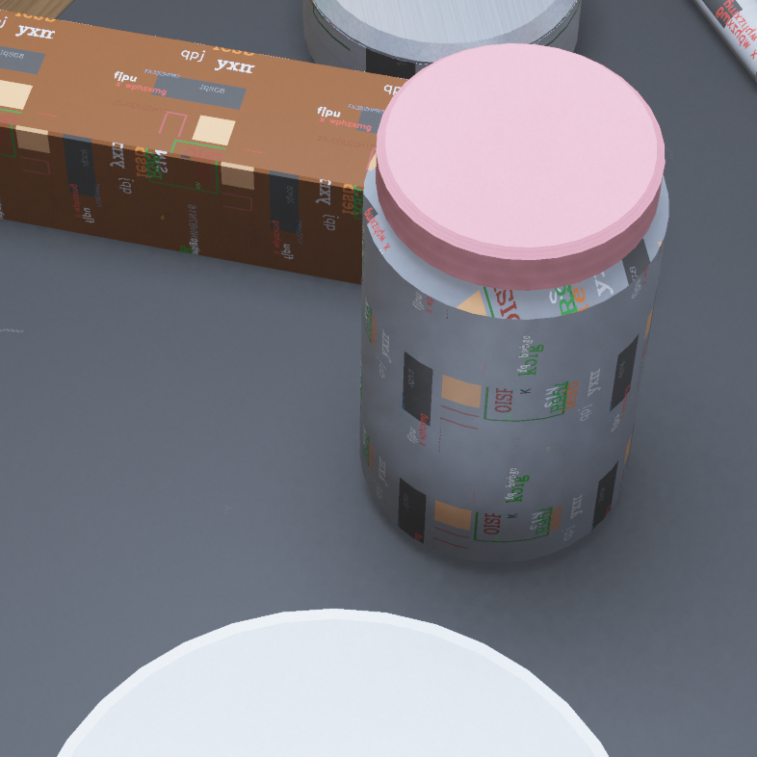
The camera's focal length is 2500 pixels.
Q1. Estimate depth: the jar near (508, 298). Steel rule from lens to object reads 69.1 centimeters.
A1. 69.1 centimeters

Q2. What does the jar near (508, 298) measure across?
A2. 8.5 centimeters

